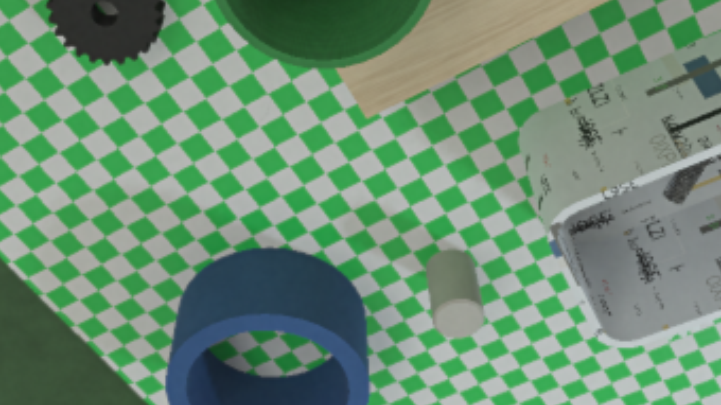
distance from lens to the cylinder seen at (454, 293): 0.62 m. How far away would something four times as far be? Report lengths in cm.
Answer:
248 cm
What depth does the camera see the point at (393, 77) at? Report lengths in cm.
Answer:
50.7 cm
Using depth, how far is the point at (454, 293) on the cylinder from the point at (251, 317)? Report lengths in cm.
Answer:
12.7 cm
